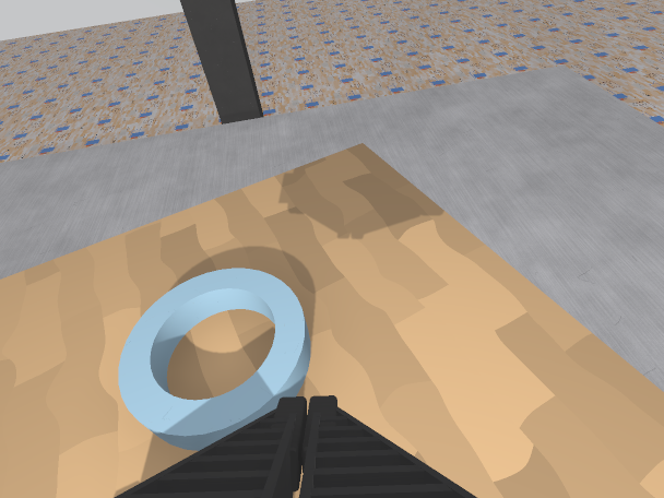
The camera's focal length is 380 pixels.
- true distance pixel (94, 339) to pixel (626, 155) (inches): 18.6
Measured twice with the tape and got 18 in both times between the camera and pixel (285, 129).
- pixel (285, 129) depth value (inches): 18
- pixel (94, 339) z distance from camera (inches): 10.8
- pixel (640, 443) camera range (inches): 7.5
